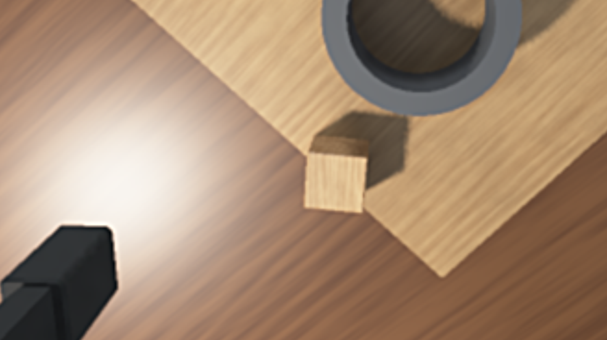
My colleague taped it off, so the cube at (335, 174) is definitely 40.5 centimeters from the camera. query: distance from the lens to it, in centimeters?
40.5 centimeters
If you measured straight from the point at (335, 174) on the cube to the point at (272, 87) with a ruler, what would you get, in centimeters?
About 6.6 centimeters
